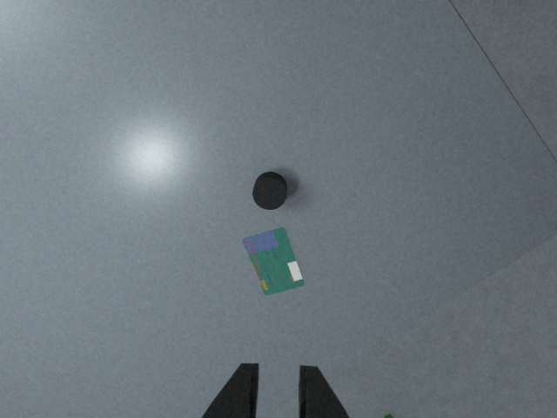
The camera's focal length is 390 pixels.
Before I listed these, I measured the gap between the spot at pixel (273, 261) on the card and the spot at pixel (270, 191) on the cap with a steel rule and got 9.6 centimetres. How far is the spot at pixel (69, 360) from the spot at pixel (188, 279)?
roughly 21.7 centimetres
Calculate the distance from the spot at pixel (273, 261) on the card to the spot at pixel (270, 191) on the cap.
9.6 centimetres
